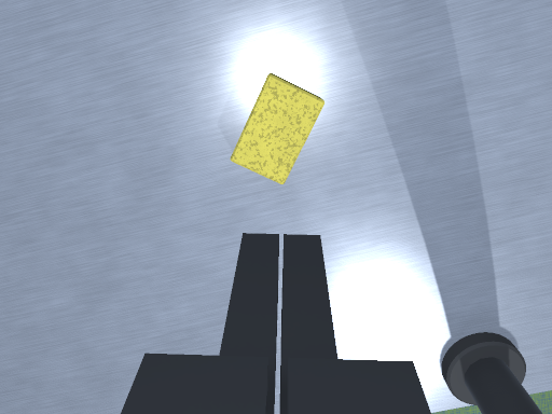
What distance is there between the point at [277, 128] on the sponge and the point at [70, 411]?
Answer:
0.441 m
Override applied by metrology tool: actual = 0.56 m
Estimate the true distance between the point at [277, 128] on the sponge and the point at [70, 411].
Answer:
0.56 m
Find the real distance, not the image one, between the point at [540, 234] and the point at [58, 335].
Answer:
0.696 m
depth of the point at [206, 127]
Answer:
0.531 m
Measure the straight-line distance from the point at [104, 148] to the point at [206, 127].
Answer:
0.133 m
